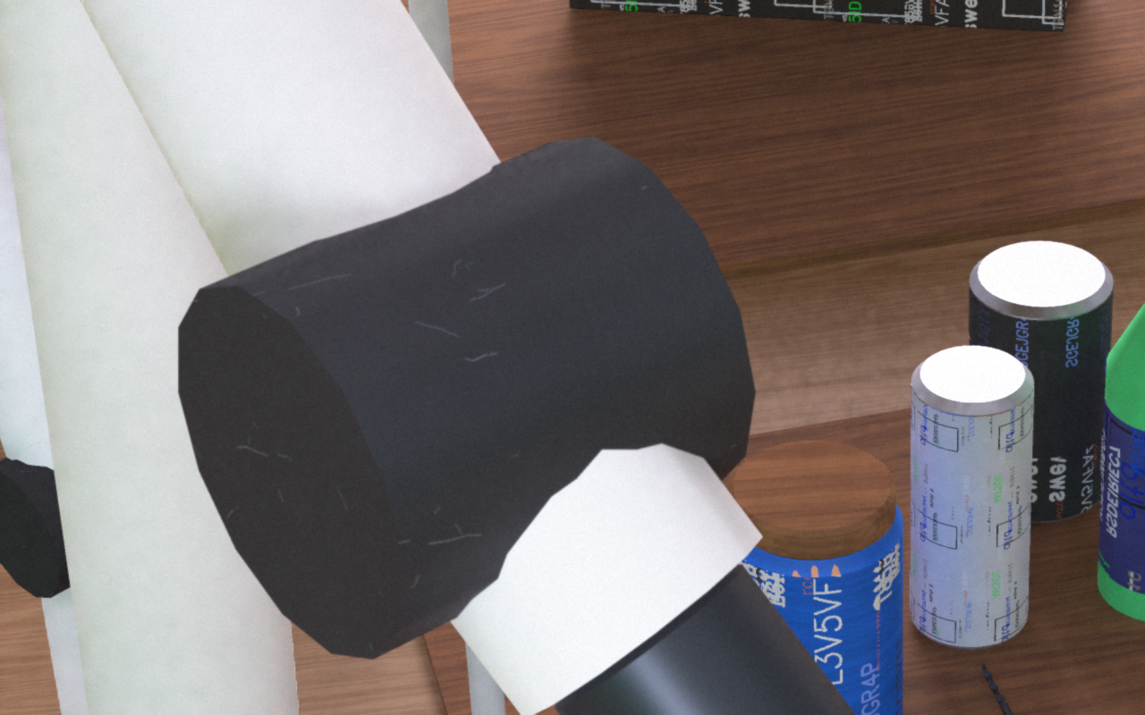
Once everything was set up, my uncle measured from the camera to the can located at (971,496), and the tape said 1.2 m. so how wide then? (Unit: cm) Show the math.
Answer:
Depth = 120.0 cm (from the question)
Opposite edges: (911, 498), (1030, 498)
Apparent span = 1030 - 911 = 119 px
Focal length ≈ 3270 px
Real span = depth × apparent span / focal length = 120.0 × 119 / 3270 = 4.4 cm
